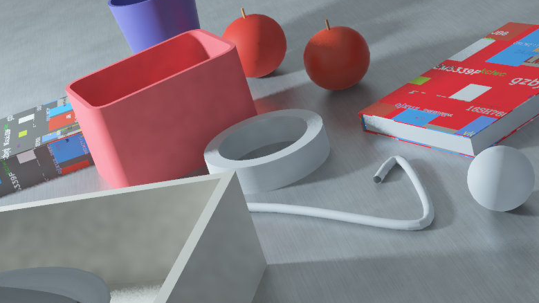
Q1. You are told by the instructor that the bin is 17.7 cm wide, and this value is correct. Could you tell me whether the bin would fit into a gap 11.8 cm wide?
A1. No

